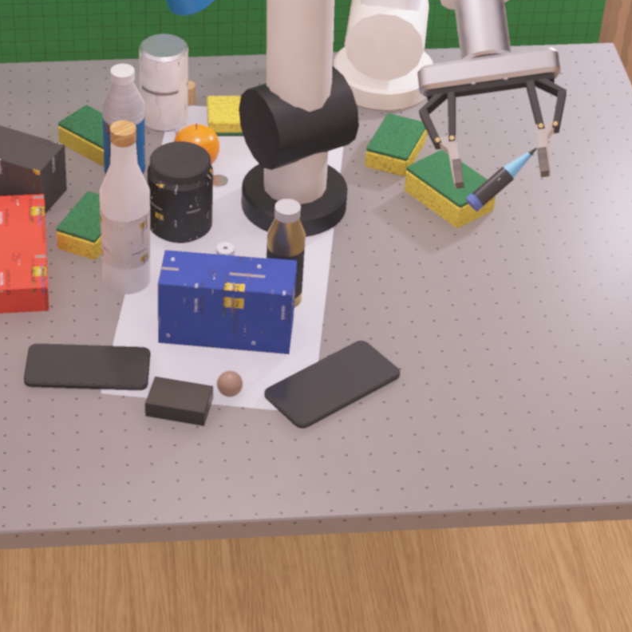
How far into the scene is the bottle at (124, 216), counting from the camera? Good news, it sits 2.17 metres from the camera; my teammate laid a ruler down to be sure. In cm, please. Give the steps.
Distance ≈ 217.0 cm, as given
Answer: 217.0 cm
